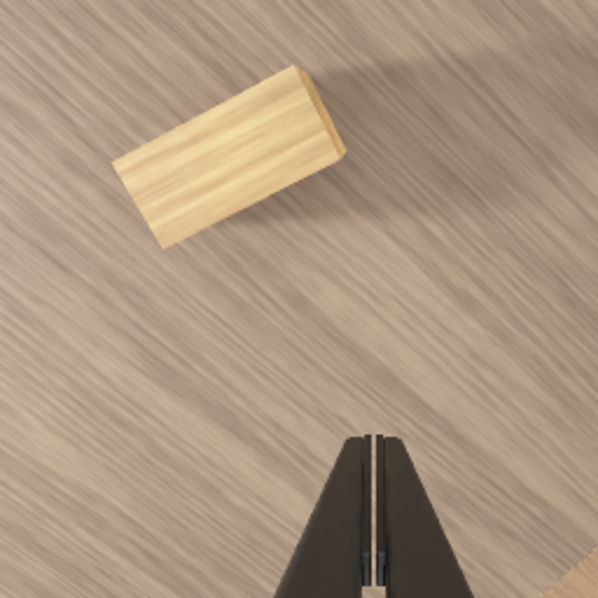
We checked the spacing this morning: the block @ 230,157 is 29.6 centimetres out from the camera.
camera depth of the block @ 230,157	29.6 centimetres
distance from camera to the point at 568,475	39.6 centimetres
